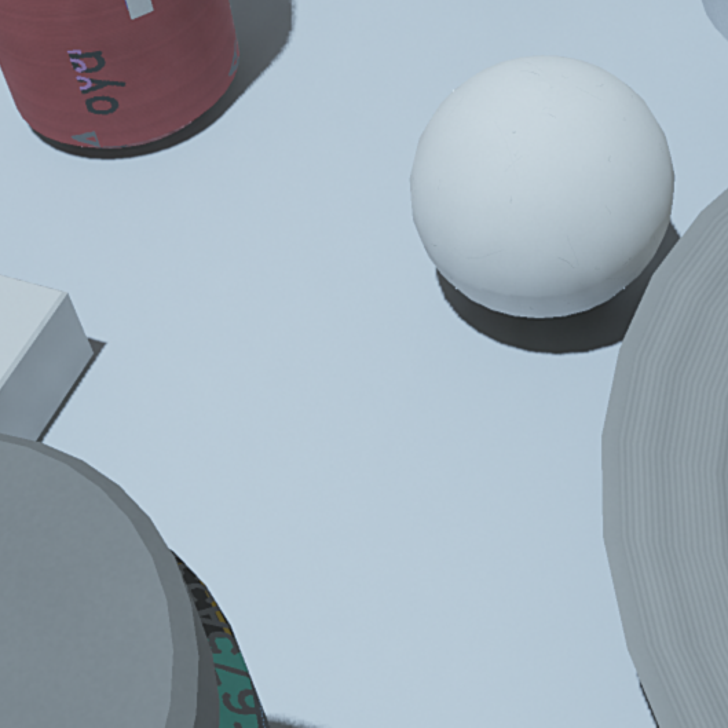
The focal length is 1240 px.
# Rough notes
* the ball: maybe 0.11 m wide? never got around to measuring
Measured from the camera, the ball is 0.243 m away.
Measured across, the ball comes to 0.054 m.
